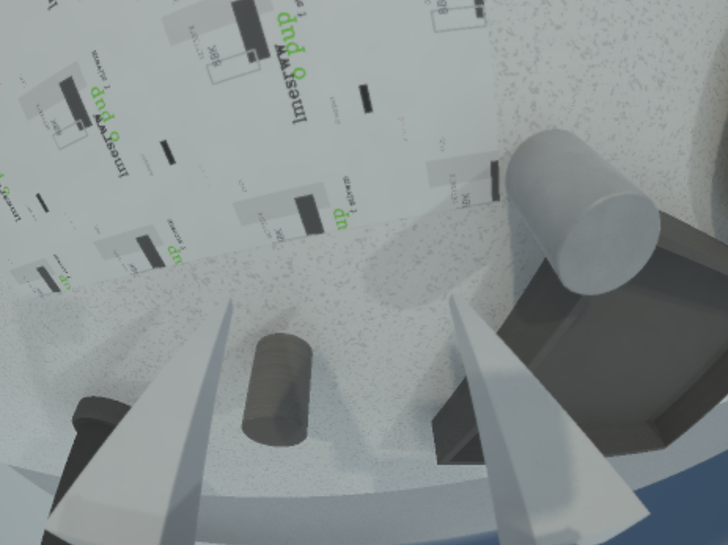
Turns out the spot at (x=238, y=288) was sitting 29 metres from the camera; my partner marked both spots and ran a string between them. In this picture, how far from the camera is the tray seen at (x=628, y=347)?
Looks like 0.244 metres.
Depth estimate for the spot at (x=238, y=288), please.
29 metres can't be right. It looks like about 0.199 metres.
